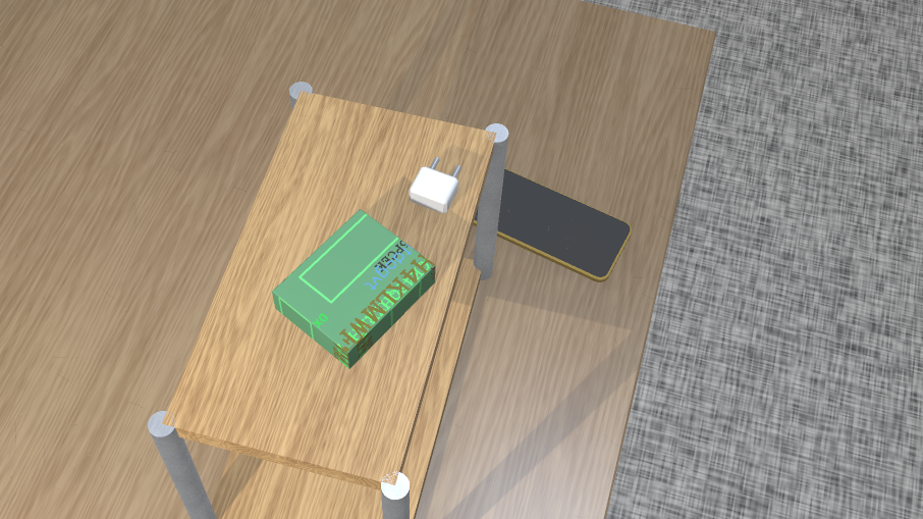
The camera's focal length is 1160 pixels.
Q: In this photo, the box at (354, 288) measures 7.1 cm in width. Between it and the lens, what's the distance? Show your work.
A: Real size ≈ 7.1 cm, as given
Opposite edges: (307, 333), (400, 239)
Size in the image = sqrt((400 - 307)^2 + (333 - 239)^2) = 132 px
Depth = focal length * real size / size in the image = 1160 * 7.1 / 132 = 62.4 cm
